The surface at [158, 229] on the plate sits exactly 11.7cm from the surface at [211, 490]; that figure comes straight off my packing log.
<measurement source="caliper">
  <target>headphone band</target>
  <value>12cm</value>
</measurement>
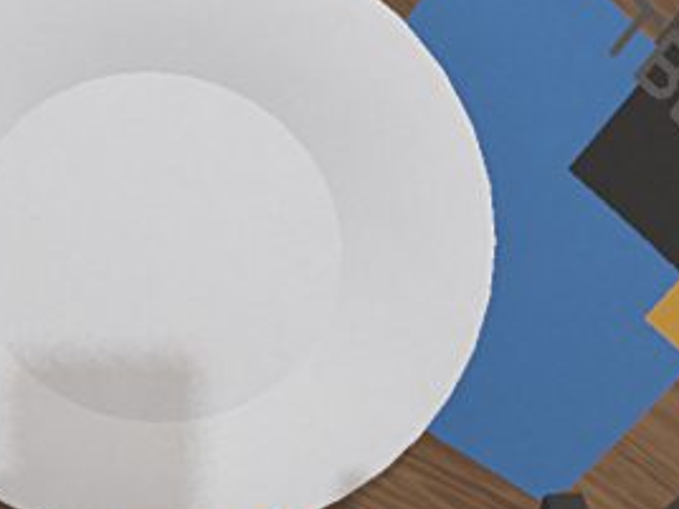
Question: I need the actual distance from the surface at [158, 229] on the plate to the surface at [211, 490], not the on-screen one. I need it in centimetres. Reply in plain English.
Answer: I get 11.7cm.

